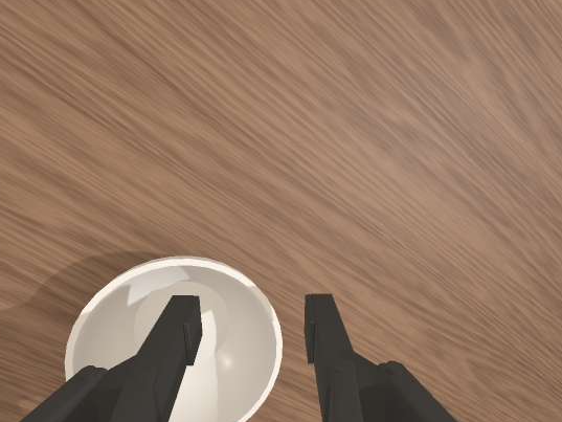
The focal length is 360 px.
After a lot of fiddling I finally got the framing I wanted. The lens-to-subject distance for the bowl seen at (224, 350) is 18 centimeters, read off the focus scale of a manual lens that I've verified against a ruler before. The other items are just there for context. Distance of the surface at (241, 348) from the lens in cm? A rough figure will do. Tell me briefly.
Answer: Depth: 18 centimeters.
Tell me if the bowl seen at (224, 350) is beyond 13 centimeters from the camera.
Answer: yes
